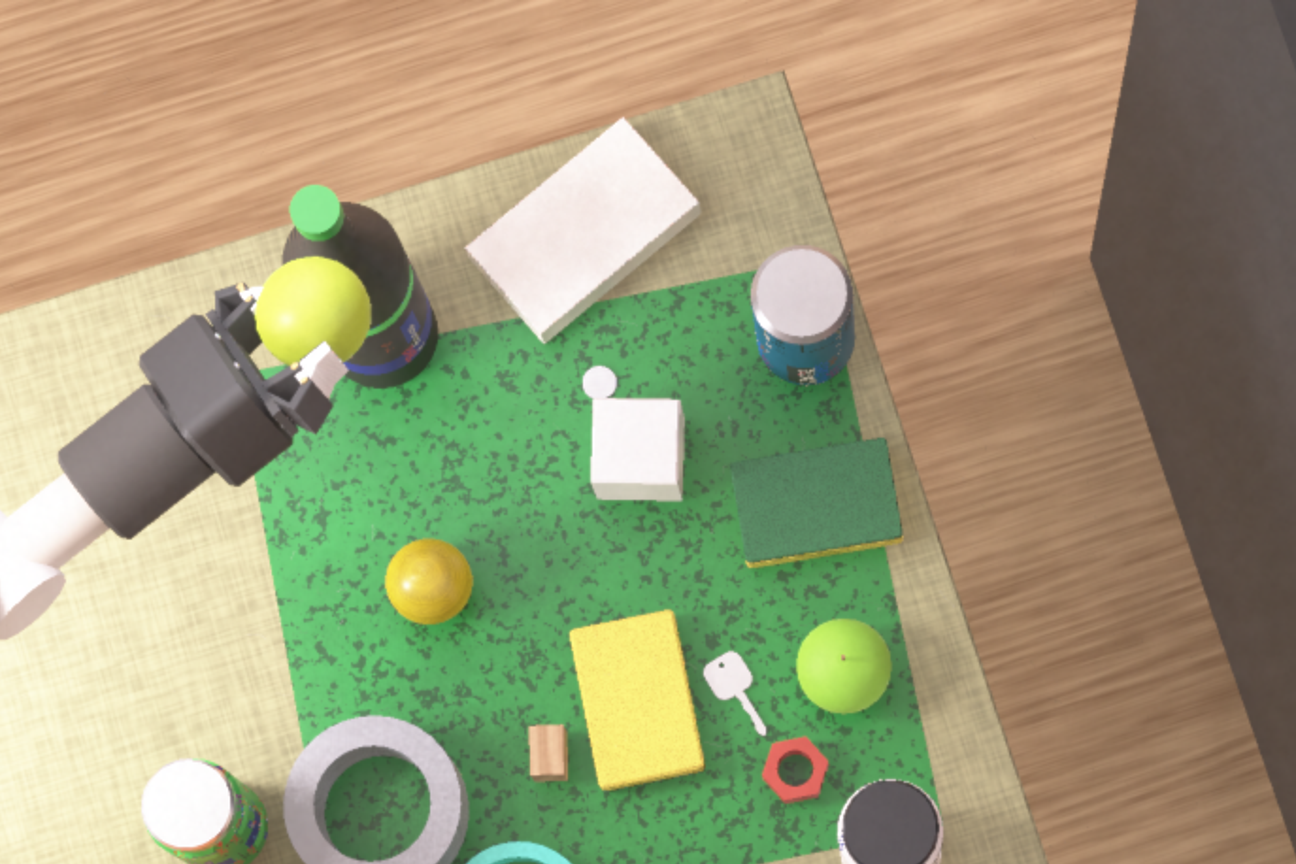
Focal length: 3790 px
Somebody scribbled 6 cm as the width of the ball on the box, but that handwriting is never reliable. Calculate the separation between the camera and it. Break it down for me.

Real size ≈ 5.5 cm
Edges: (385, 581), (470, 581)
Apparent size = 470 − 385 = 85 px
Depth = focal length × real size ÷ apparent size = 3790 × 5.5 ÷ 85 = 245.2 cm
